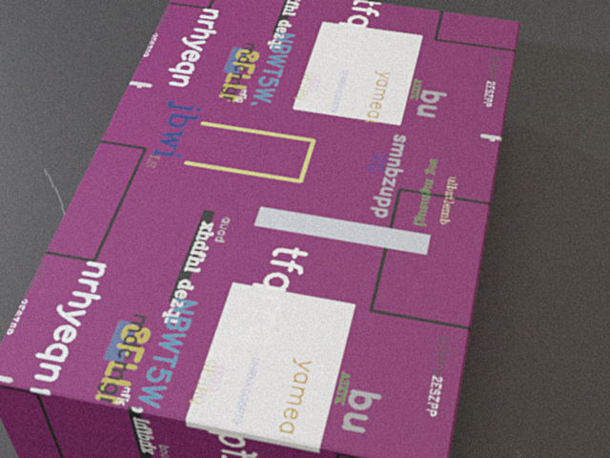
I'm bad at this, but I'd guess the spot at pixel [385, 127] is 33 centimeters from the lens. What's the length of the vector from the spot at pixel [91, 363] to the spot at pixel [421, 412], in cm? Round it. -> 11 centimeters
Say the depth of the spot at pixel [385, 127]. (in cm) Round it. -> 44 centimeters
